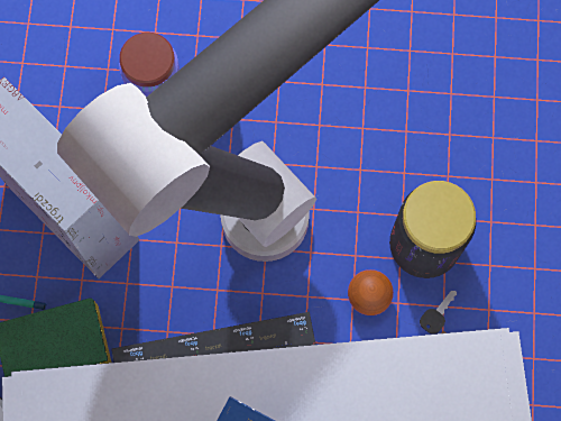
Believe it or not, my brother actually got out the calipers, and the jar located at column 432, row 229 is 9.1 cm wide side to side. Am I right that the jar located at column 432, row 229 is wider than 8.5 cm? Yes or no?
yes
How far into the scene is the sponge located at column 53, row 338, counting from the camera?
It's 151.9 cm away.
